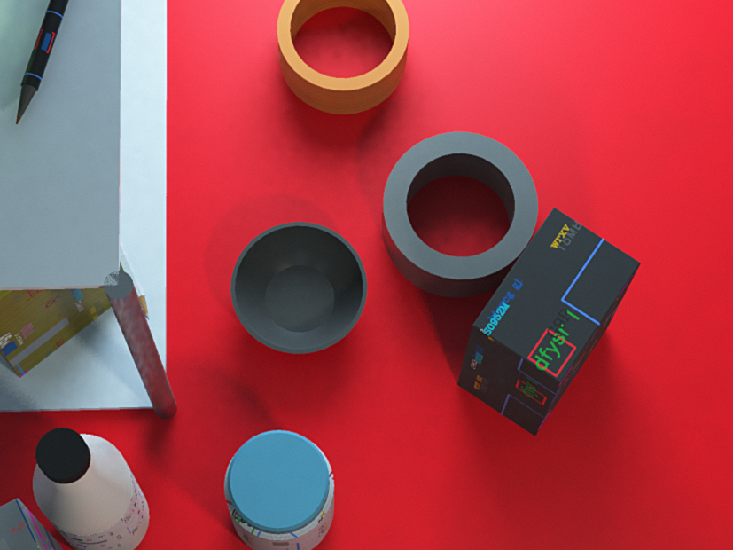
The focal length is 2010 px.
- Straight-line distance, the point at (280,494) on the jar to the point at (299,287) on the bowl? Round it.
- approximately 8 in
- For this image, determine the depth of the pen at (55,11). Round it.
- approximately 45 in
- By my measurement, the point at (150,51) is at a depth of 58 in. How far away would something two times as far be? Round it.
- 116 in
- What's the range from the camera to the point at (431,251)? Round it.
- approximately 55 in
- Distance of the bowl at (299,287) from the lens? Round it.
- approximately 56 in
